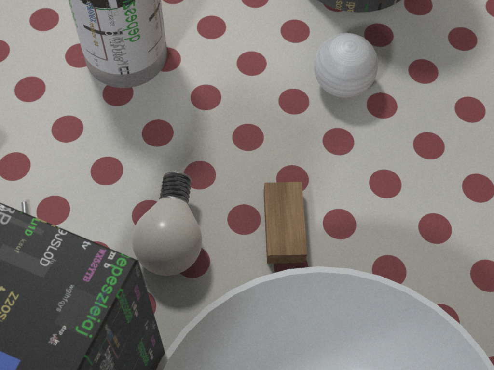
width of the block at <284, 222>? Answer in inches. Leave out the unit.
0.9
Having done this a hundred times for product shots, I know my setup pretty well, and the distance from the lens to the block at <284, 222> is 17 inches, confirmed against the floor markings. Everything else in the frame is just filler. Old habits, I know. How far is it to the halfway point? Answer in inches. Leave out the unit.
8.5
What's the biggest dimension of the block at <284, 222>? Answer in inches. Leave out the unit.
1.8
